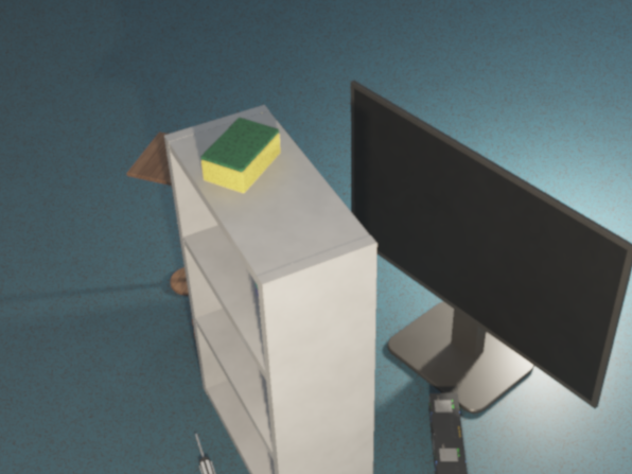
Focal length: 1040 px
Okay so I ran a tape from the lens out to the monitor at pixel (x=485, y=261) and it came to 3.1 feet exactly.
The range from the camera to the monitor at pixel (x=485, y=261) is 3.1 feet.
